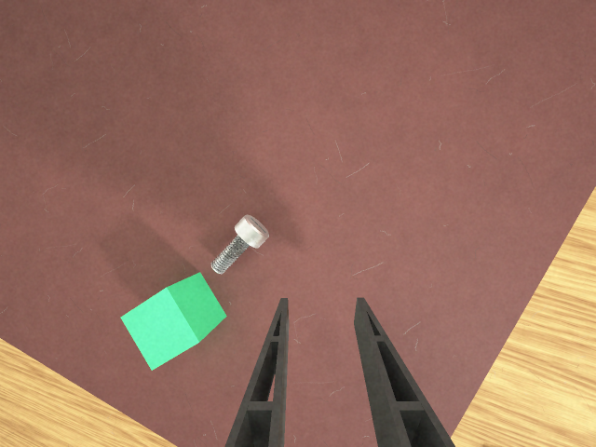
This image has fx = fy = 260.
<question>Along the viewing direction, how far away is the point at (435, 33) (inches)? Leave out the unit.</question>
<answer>6</answer>
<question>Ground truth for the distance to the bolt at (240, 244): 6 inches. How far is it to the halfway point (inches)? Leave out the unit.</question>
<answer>3</answer>
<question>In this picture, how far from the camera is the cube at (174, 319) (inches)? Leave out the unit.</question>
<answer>5</answer>
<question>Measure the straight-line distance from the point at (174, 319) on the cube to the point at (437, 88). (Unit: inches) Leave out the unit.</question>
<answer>8</answer>
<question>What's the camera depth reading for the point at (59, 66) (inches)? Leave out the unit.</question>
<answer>7</answer>
